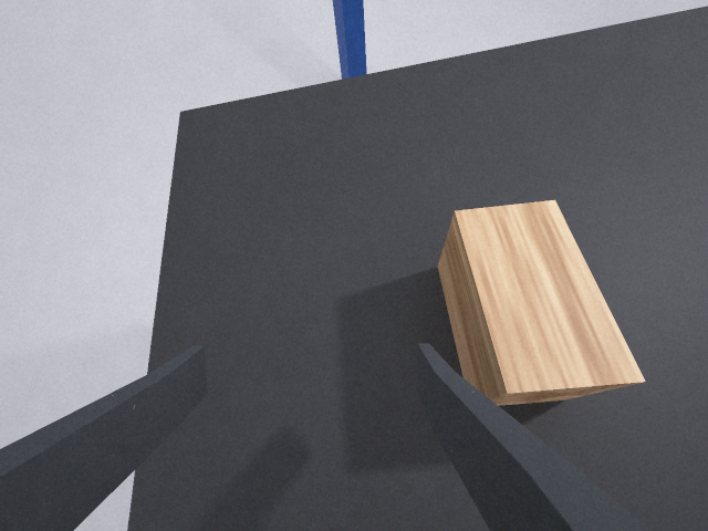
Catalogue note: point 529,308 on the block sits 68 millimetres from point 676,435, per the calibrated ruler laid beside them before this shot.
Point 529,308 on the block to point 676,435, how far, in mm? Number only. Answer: 68
